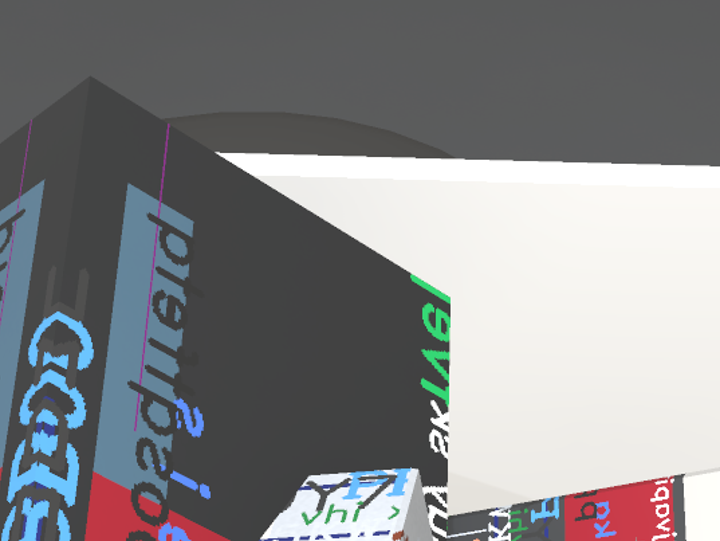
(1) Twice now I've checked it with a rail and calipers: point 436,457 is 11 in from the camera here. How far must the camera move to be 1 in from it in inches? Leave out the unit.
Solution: 10
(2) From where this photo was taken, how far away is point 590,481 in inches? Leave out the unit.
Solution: 13.8
